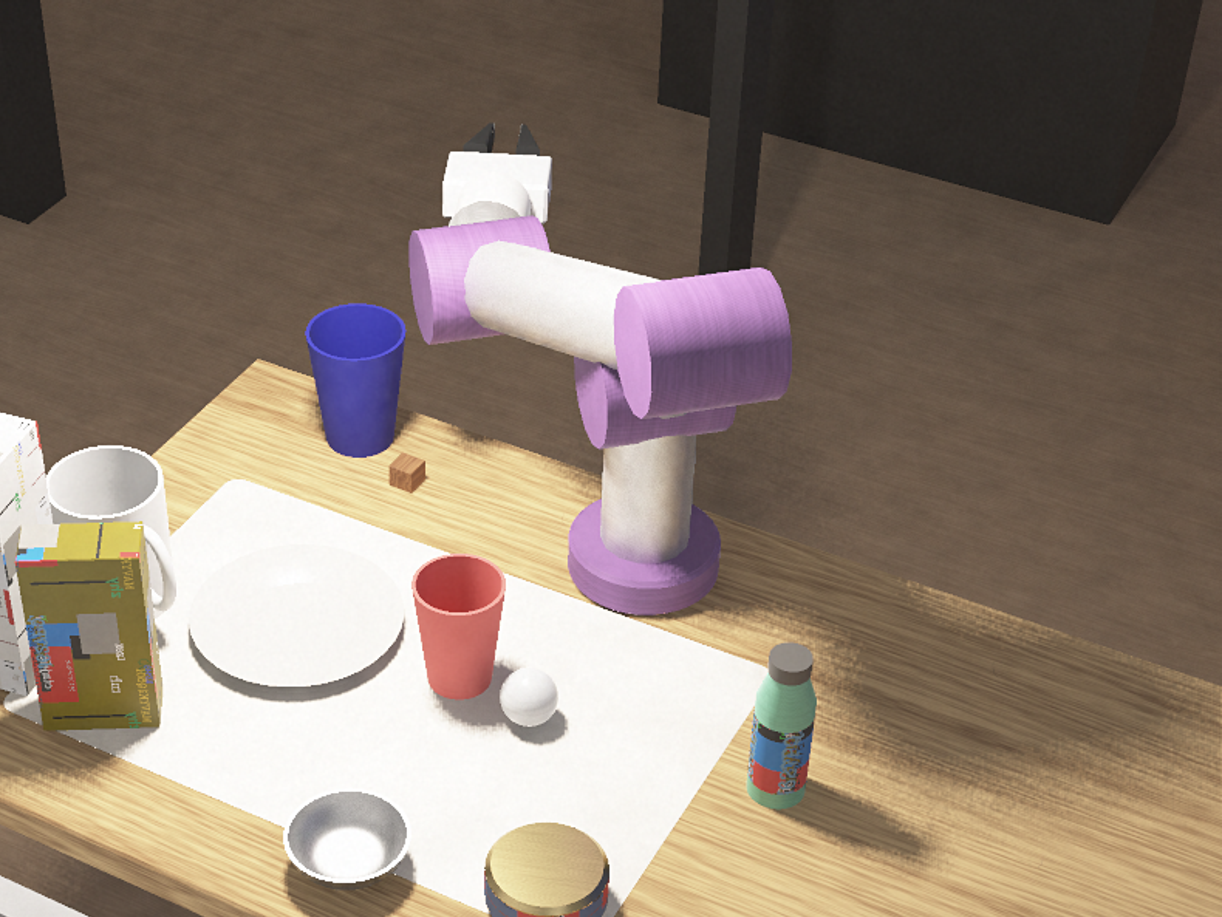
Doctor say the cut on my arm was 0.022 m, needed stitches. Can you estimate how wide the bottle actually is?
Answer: 0.04 m.
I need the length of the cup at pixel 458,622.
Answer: 0.11 m.
